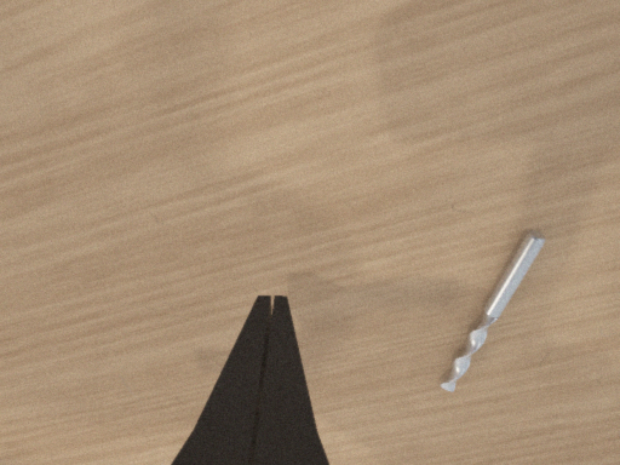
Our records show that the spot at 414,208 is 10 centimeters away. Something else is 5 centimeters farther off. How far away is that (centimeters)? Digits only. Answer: 15
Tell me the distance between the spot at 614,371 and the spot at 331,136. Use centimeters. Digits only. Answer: 10
